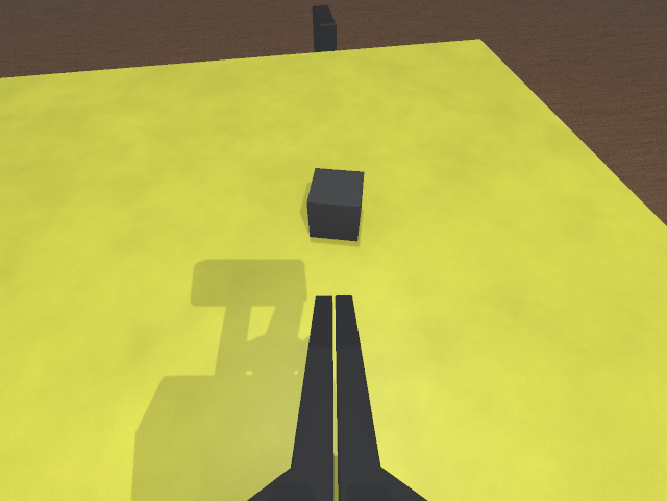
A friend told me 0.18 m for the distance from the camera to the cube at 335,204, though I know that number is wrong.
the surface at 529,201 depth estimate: 0.298 m.
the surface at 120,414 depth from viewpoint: 0.198 m.
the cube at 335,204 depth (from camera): 0.246 m.
